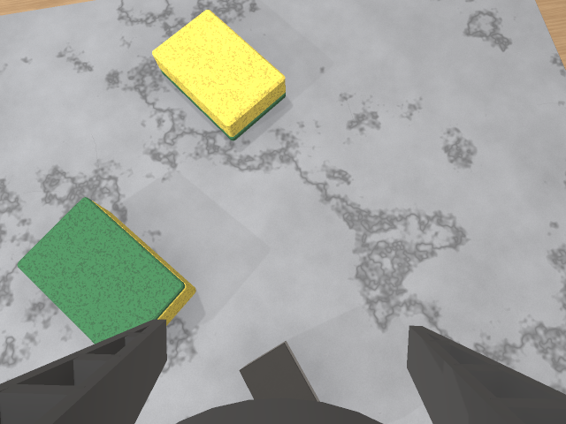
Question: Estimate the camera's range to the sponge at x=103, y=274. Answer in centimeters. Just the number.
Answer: 26.5

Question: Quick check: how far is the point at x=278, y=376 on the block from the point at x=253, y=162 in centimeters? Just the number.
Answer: 16.5

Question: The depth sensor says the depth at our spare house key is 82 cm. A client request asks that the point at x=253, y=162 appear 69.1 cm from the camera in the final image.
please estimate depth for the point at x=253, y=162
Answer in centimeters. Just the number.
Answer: 32.6

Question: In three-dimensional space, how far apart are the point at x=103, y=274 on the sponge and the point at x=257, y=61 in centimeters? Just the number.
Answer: 19.7

